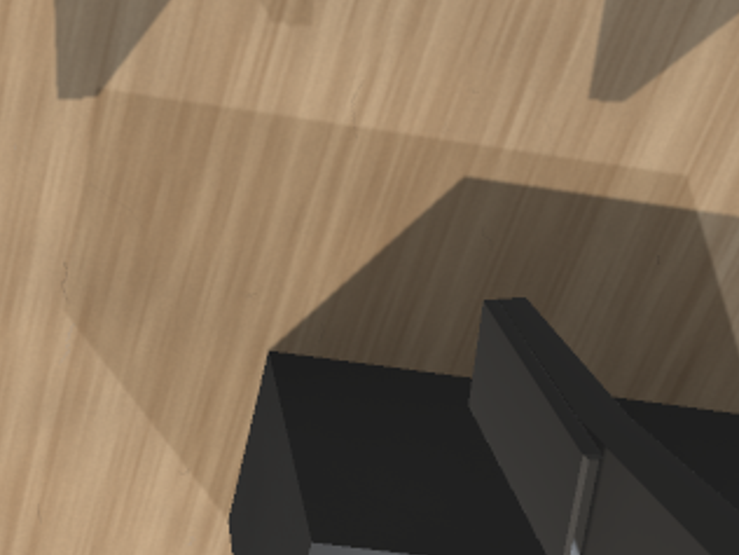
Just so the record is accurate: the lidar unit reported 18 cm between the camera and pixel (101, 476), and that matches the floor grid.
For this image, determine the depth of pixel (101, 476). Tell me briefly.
18 cm, as you mentioned.
